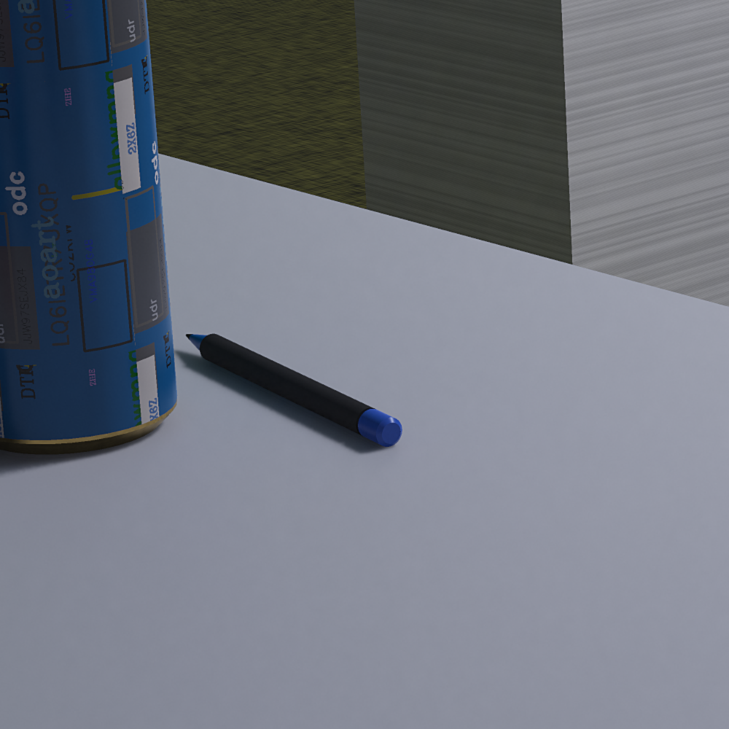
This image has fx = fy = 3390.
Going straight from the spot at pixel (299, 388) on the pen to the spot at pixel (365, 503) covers 3 in.
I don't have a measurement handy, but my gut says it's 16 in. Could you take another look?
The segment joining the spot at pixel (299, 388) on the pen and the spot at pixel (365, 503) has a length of 3 in.
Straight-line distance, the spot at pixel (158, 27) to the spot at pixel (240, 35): 6 in.
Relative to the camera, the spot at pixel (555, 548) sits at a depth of 28 in.
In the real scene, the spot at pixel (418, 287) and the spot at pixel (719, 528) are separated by 8 in, point to point.
